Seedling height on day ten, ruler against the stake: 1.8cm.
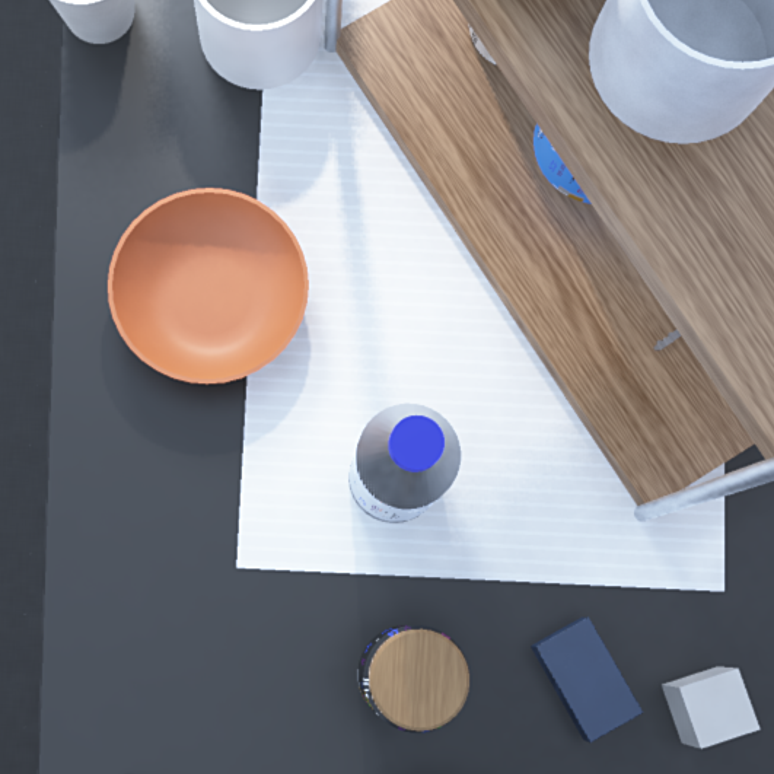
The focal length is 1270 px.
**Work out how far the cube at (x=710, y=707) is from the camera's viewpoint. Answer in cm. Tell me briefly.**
It's roughly 80.2 cm from the lens.

